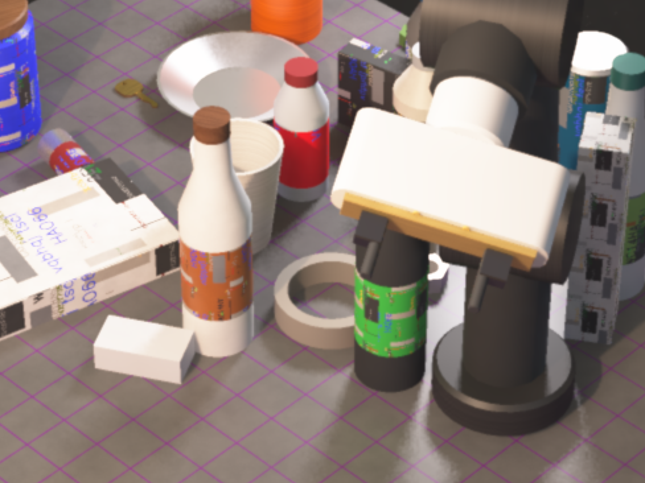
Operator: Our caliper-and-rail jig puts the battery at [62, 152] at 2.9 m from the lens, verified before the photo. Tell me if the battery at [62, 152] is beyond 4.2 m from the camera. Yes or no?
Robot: no
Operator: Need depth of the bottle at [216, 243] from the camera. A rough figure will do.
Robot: 2.6 m
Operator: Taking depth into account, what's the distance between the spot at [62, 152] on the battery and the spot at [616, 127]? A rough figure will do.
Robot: 0.7 m
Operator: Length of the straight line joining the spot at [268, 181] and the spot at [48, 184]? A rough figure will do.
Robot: 0.3 m
